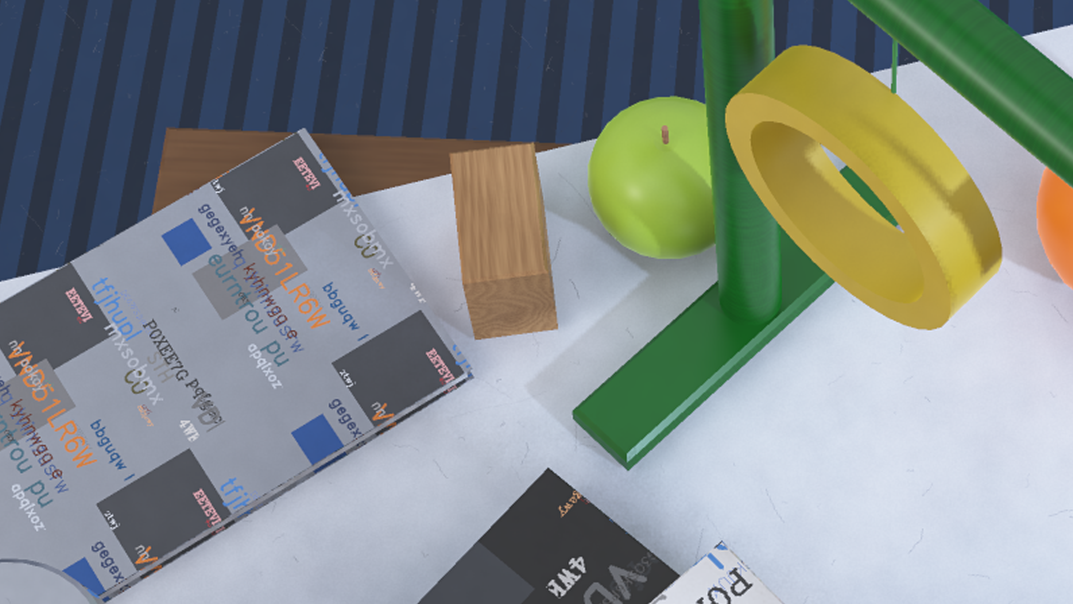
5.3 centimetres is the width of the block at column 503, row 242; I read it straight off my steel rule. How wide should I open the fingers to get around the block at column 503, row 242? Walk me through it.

Real size = 5.3 cm, as given
So the width is 5.3 cm.
